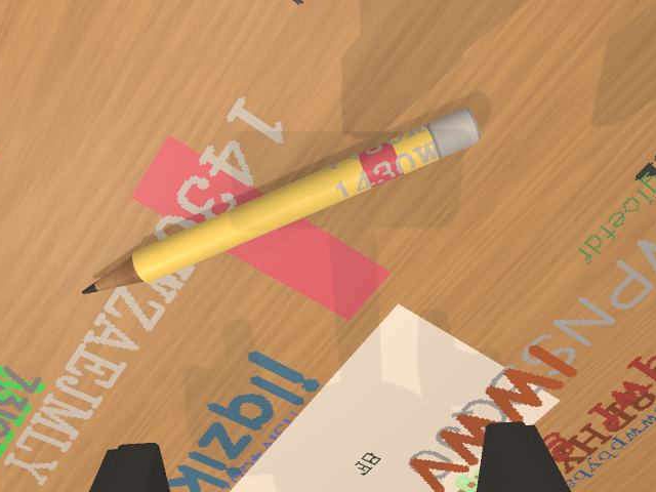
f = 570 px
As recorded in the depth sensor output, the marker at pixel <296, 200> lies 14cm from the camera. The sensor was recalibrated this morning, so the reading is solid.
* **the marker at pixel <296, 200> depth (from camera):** 14cm
